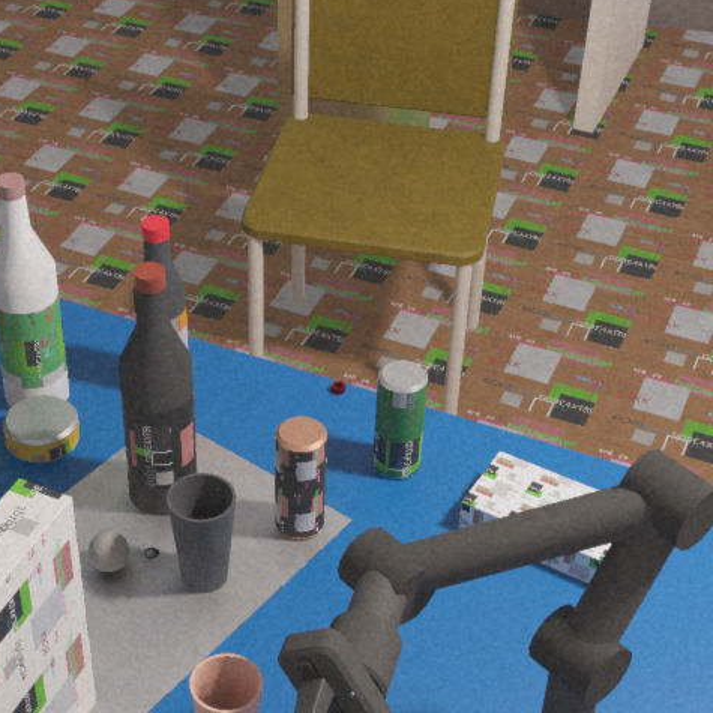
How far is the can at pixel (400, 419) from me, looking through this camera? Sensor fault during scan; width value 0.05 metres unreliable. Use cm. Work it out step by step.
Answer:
Physical size: about 5.3 cm
Edges: (375, 418), (424, 421)
Size in pixels = sqrt((424 - 375)^2 + (421 - 418)^2) = 49 px
Focal length: about 1480 px
Distance from the camera = focal length * physical size / size in pixels = 1480 * 5.3 / 49 = 160.1 cm
